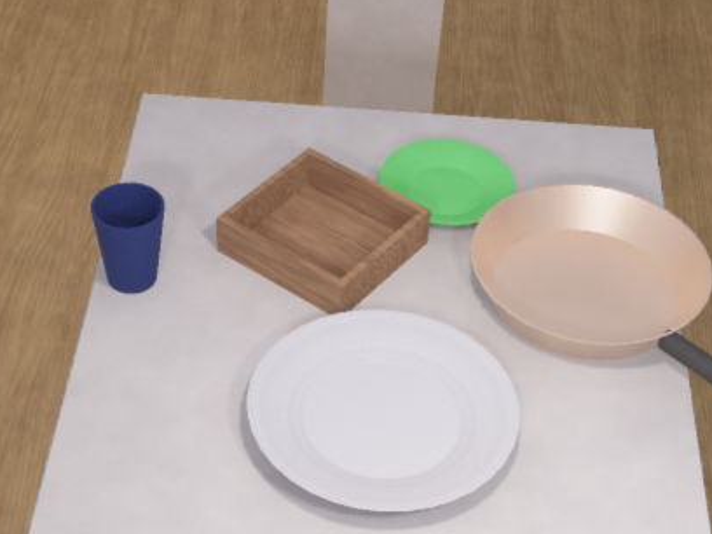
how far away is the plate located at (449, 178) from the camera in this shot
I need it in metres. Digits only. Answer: 1.7
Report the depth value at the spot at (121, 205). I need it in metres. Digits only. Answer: 1.53
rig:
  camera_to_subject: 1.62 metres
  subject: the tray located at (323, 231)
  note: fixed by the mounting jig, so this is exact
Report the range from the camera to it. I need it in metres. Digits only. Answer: 1.62
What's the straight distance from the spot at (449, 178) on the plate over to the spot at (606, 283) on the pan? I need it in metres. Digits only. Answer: 0.22
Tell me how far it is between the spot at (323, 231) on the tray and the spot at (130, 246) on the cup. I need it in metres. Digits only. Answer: 0.23
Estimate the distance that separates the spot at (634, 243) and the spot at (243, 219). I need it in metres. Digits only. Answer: 0.41
